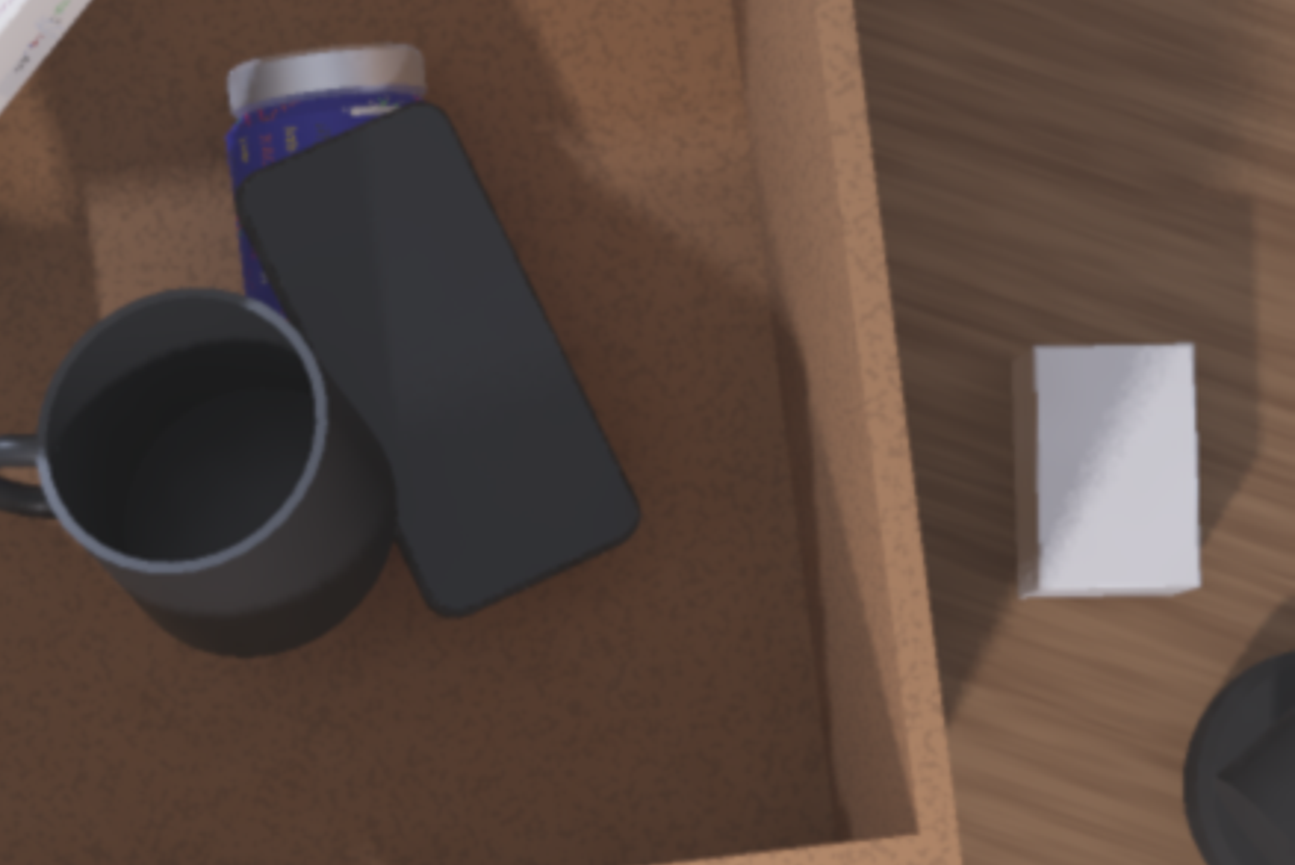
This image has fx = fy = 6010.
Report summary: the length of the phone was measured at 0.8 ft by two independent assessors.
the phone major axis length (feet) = 0.8
